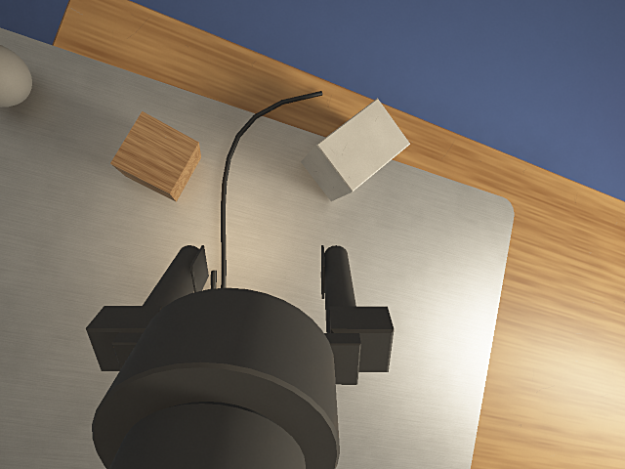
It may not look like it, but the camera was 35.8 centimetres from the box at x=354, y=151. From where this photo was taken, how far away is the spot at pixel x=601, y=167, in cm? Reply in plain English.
The depth is 175.2 centimetres.
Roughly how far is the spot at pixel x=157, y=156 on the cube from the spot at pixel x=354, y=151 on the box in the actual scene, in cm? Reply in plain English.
18.5 centimetres
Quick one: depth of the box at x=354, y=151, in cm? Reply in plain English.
The answer is 35.8 centimetres.
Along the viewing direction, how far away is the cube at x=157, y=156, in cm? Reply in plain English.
That's 32.4 centimetres.
